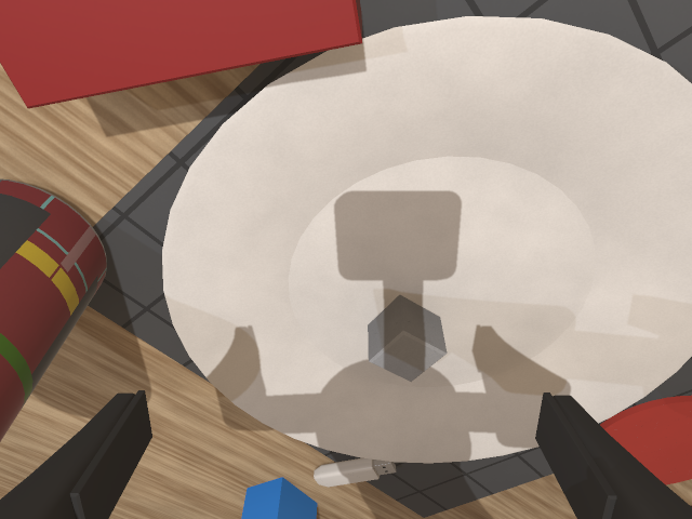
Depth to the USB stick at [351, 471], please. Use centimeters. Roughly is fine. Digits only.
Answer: 31
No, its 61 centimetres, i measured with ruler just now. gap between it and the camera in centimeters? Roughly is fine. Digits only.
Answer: 61
